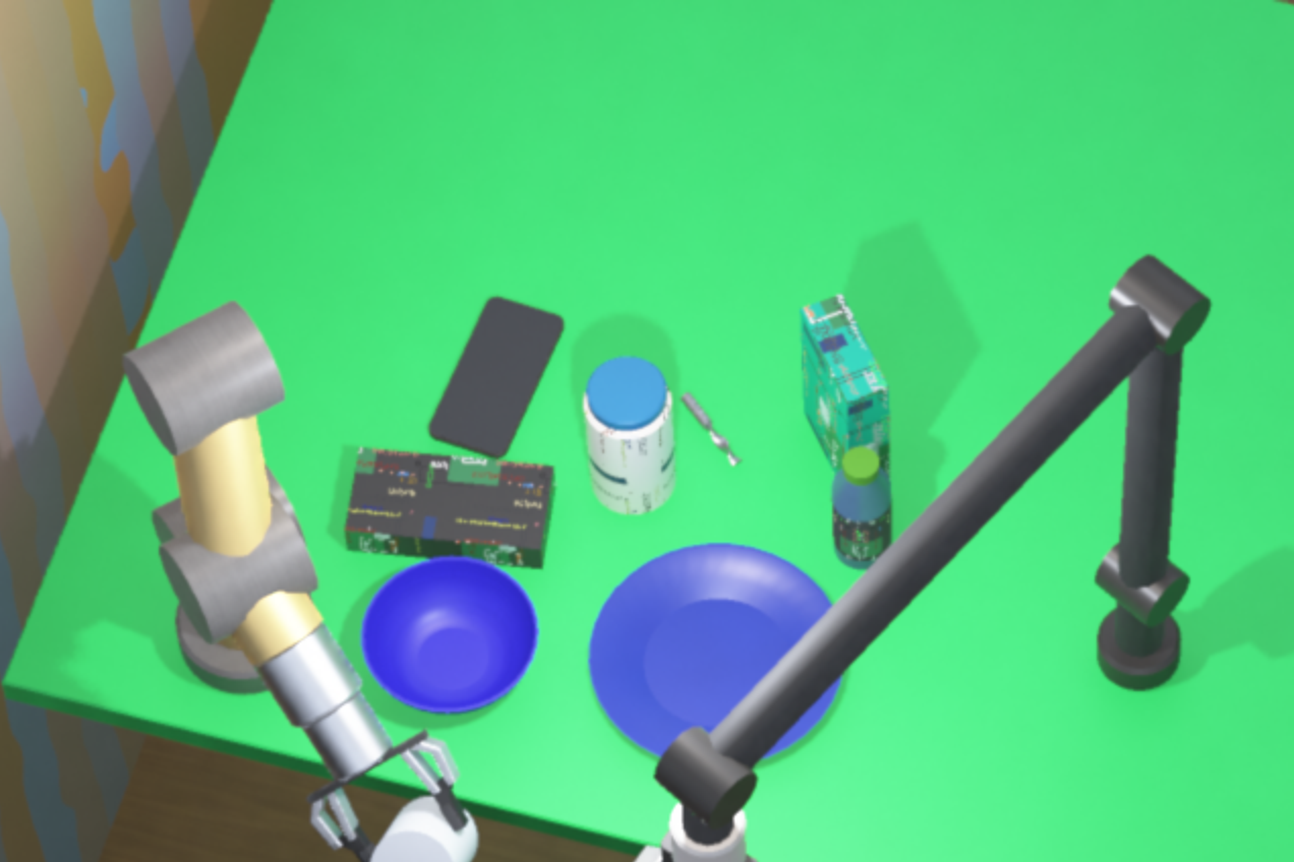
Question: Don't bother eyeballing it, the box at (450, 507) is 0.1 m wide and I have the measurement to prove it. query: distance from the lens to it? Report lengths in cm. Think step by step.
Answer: Real size = 10.0 cm (your figure)
Endpoints: (445, 556), (454, 457)
Apparent size = sqrt((454 - 445)^2 + (556 - 457)^2) = 99 px
Focal length ≈ 6570 px
Distance = focal length * real size / apparent size = 6570 * 10.0 / 99 = 663.6 cm
